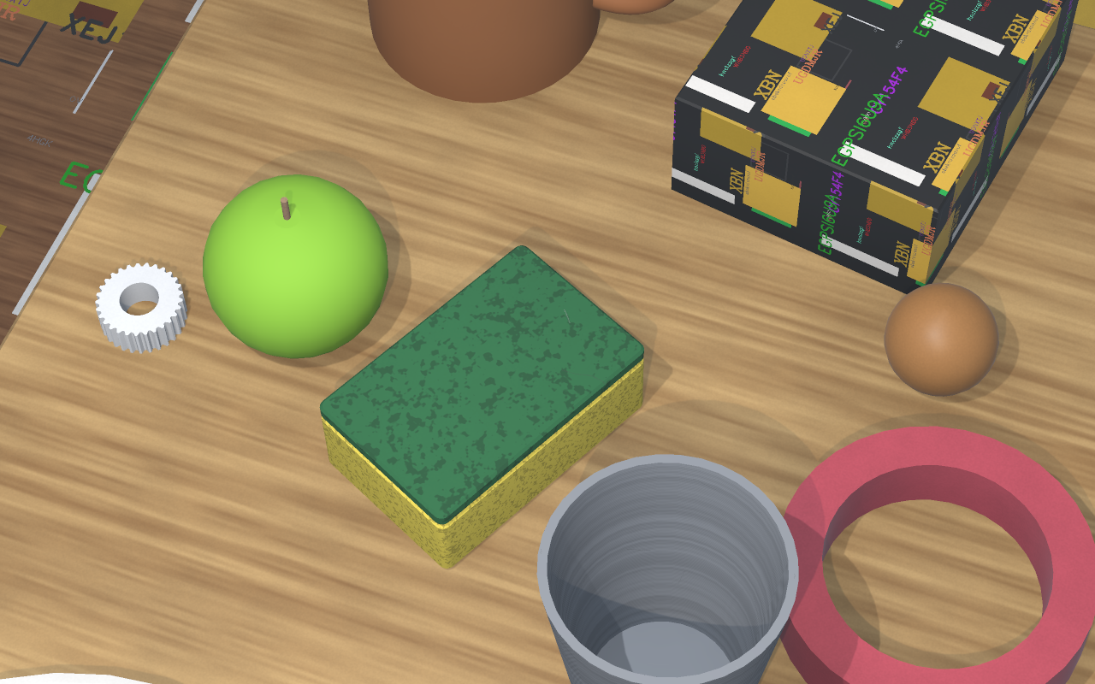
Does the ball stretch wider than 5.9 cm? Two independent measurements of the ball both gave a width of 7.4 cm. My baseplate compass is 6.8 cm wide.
Yes.
